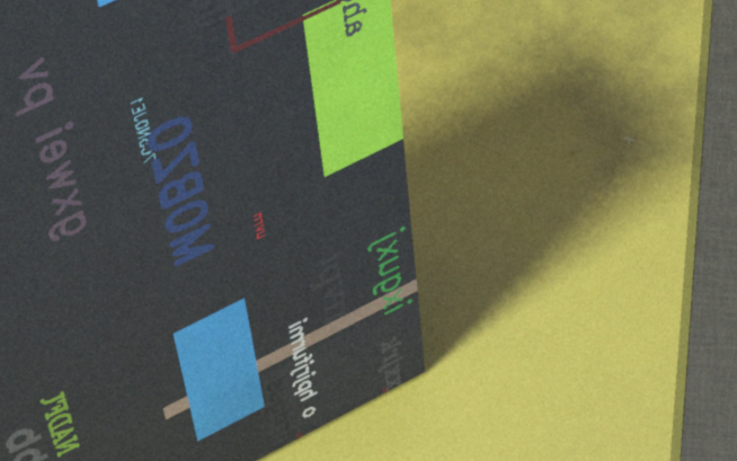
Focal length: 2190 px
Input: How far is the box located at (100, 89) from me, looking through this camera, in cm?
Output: roughly 36.9 cm
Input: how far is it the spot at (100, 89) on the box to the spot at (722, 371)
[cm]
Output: roughly 106.3 cm
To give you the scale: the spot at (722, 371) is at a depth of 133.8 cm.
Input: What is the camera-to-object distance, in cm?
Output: 133.8 cm
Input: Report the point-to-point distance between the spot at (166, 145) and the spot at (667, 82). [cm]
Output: roughly 17.3 cm
